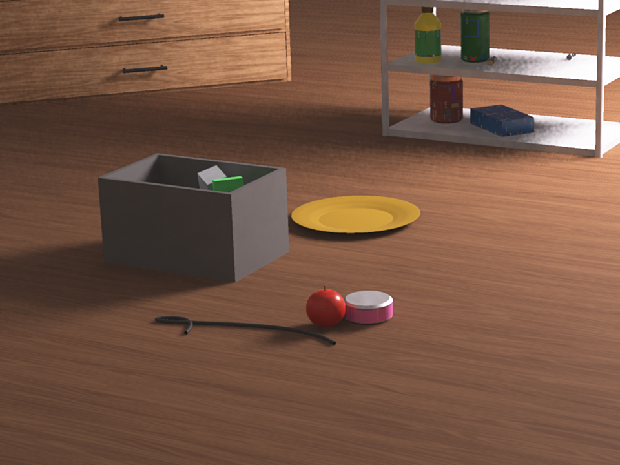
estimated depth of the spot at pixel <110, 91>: 4.5m.
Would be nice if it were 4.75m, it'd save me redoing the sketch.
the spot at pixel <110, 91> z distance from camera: 4.5m.
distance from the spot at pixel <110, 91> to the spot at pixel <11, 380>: 2.09m.
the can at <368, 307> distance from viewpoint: 2.68m.
